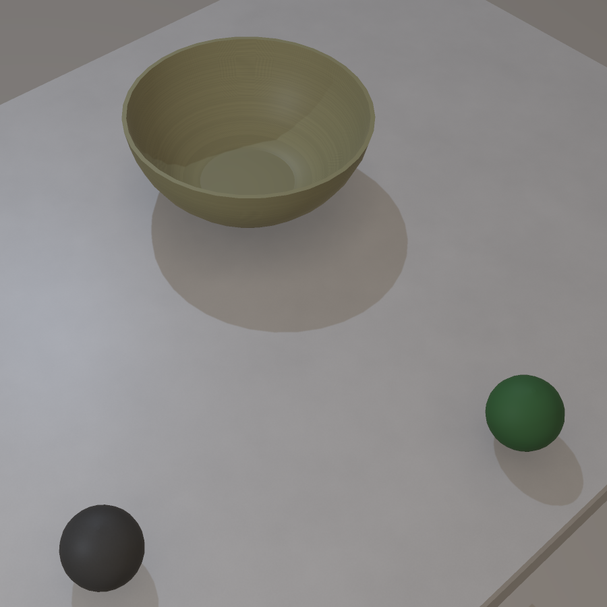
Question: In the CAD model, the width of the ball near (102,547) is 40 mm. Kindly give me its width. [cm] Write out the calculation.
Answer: True size ~ 4.0 cm, as given
No estimate is needed, so the answer is 4.0 cm.
